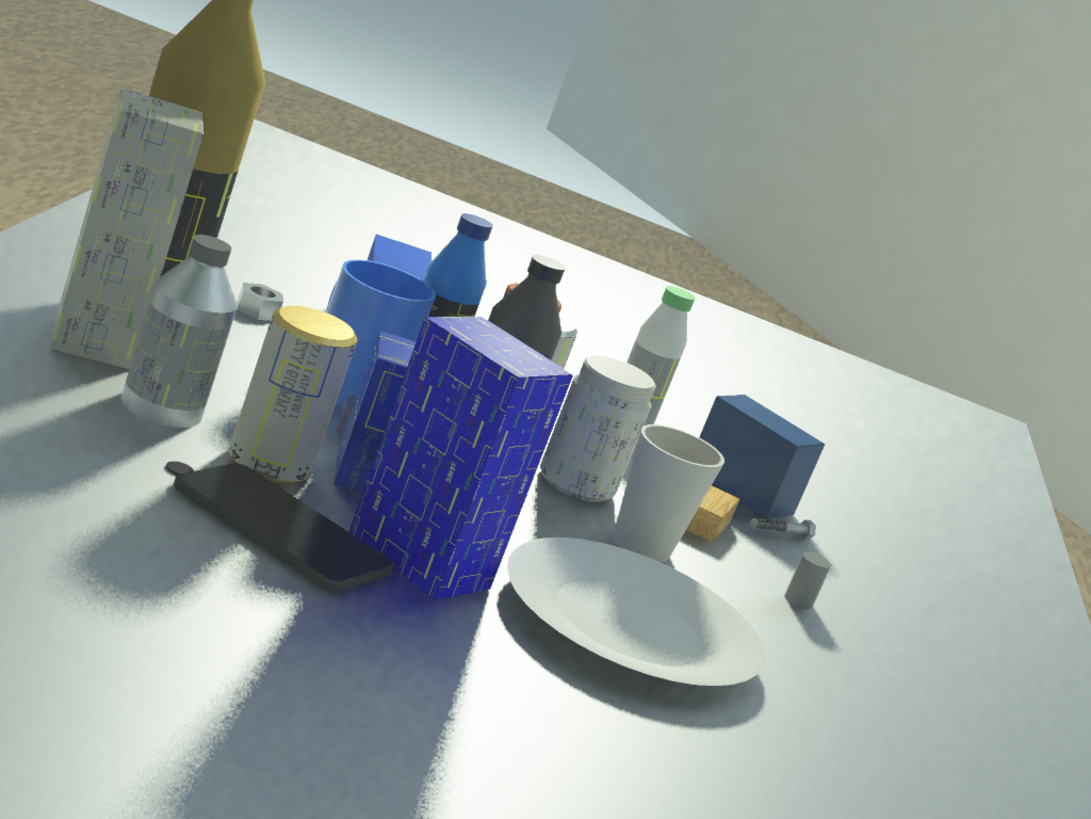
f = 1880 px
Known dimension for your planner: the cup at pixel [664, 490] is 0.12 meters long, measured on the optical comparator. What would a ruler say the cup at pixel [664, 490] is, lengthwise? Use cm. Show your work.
True size ≈ 12.0 cm (as stated)
There's nothing to calculate: the length is 12.0 cm.
